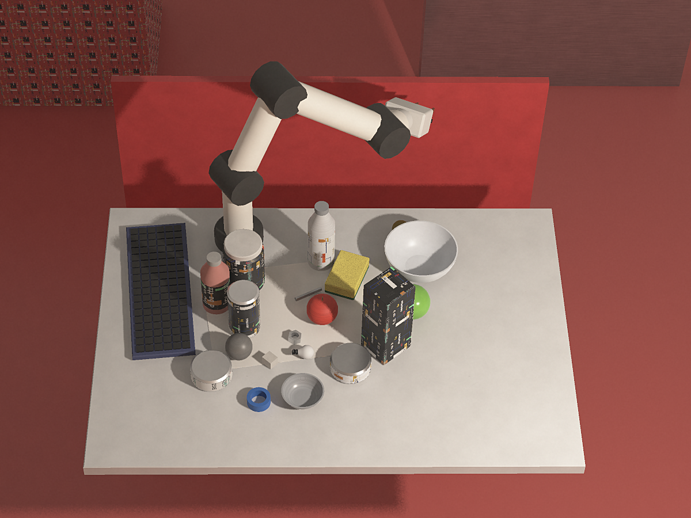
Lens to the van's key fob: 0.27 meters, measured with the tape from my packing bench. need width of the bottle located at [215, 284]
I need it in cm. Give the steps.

Distance: about 338.0 cm
Endpoints: (201, 283), (229, 282)
Apparent span = sqrt((229 - 201)^2 + (283 - 282)^2) = 28 px
Focal length: about 1630 px
True span = distance * apparent span / focal length = 338.0 * 28 / 1630 = 5.8 cm
